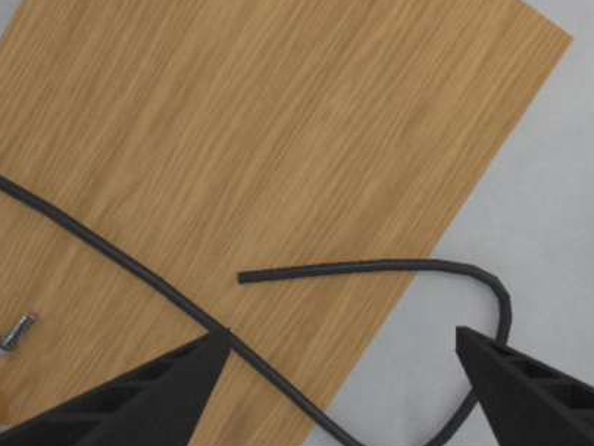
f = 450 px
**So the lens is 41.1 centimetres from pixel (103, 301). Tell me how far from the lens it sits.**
41.1 centimetres.

